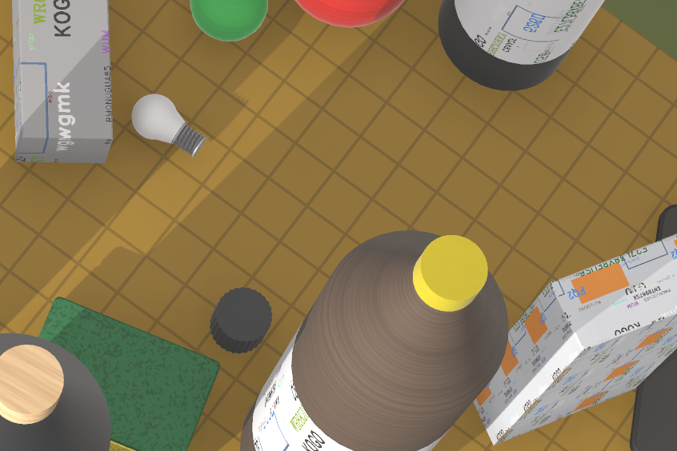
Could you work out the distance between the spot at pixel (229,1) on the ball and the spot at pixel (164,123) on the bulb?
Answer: The distance from the spot at pixel (229,1) on the ball to the spot at pixel (164,123) on the bulb is 0.08 m.
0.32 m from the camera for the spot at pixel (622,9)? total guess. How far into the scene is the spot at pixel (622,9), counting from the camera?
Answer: Measured from the camera, the spot at pixel (622,9) is 2.49 m away.
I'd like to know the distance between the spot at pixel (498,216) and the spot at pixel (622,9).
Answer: Taking depth into account, the spot at pixel (498,216) and the spot at pixel (622,9) are 0.9 m apart.
